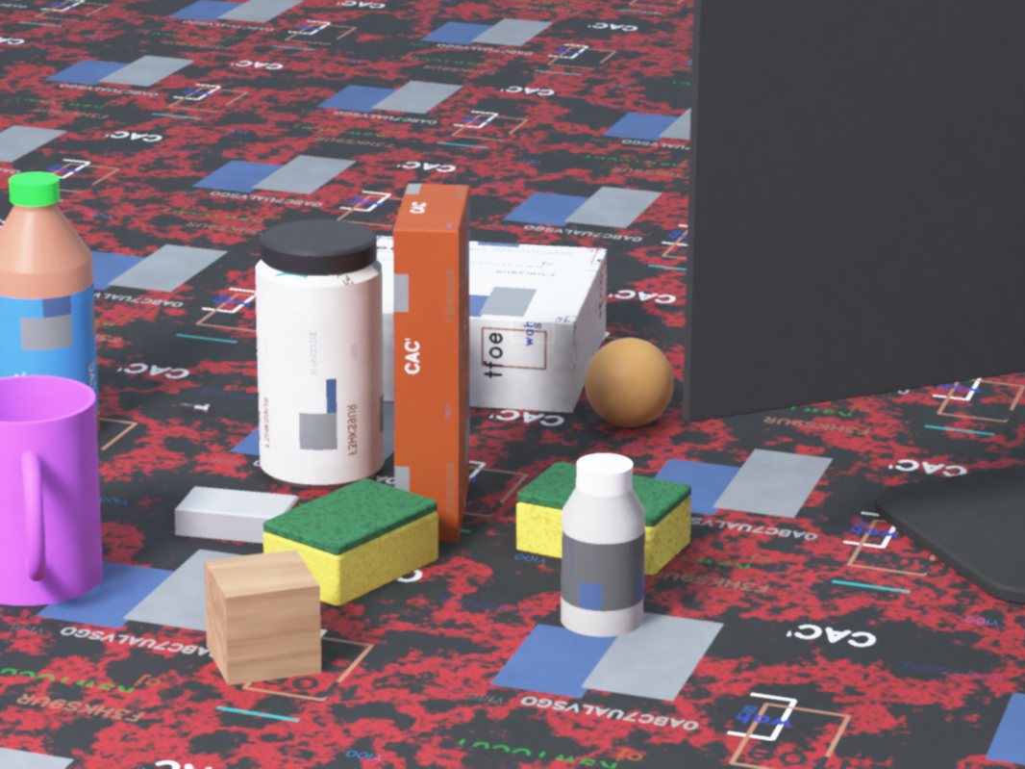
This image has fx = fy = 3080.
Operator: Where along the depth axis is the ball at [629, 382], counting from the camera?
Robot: 1.93 meters
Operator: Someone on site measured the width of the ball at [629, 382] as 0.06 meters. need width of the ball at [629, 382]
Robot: 0.06 meters
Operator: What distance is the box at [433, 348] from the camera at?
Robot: 1.87 meters
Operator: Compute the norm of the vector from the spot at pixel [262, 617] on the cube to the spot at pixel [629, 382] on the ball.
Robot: 0.44 meters
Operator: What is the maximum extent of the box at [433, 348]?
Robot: 0.2 meters
